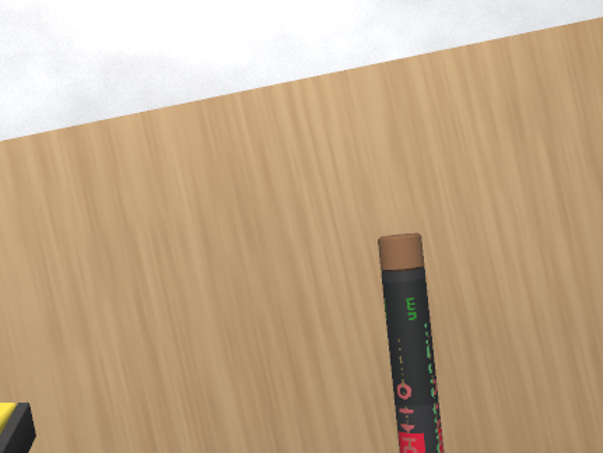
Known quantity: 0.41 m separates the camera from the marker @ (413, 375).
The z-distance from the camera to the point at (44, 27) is 0.42 m.
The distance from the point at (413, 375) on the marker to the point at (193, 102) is 0.18 m.
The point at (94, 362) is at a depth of 0.42 m.
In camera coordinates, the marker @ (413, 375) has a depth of 0.41 m.
